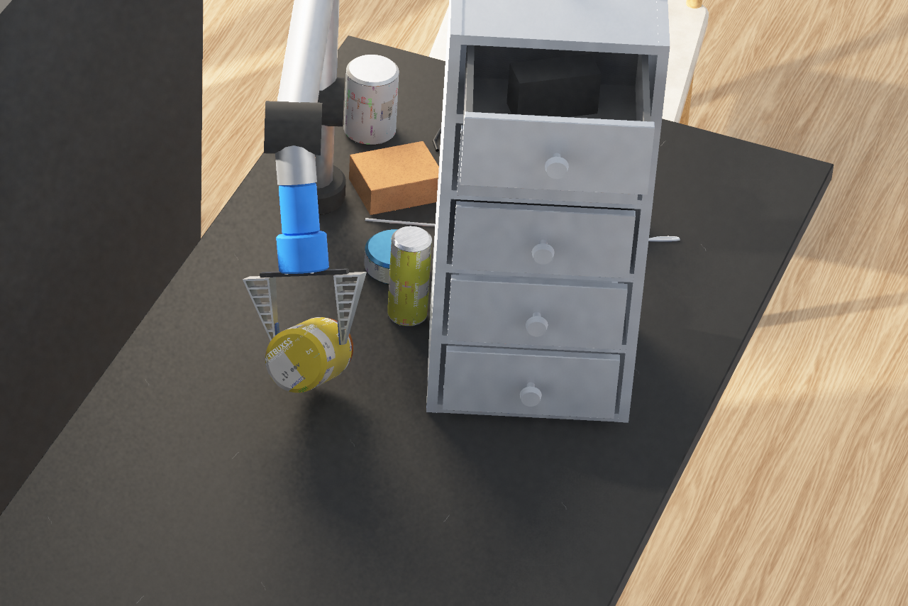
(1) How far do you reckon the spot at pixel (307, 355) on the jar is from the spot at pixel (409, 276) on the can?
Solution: Around 24 cm.
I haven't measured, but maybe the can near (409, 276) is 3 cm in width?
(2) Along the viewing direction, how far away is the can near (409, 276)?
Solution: That's 468 cm.
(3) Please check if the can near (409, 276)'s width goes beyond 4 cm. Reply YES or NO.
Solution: YES
